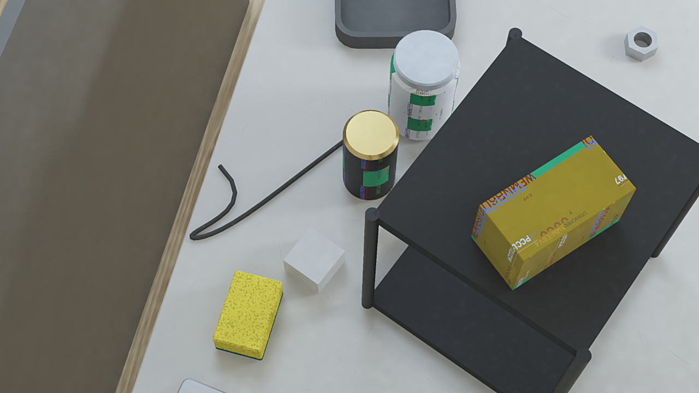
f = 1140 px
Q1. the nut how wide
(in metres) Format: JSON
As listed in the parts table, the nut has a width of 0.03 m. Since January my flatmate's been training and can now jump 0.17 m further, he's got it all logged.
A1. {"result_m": 0.03}

